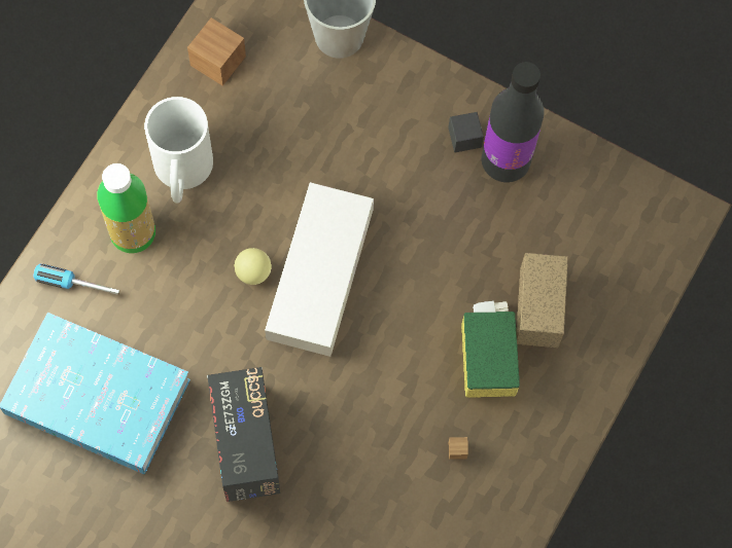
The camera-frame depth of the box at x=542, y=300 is 6.5 feet.
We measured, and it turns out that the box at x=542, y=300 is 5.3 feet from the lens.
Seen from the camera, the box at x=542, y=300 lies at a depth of 5.3 feet.
